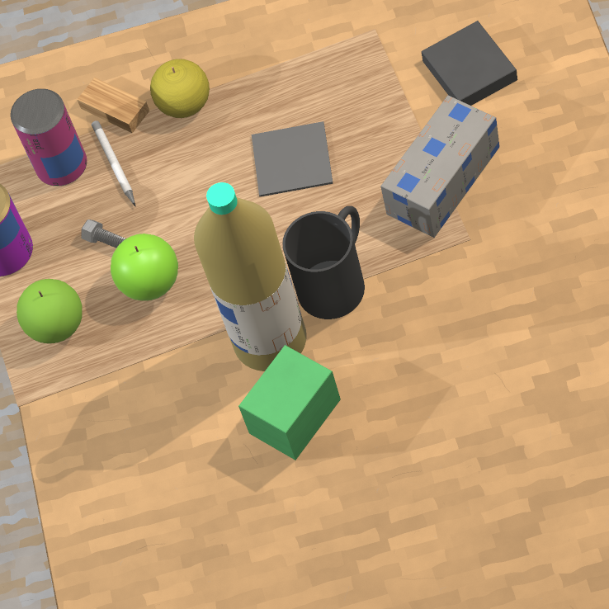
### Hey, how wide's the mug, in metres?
0.08

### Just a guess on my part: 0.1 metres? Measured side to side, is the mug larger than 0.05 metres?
Yes

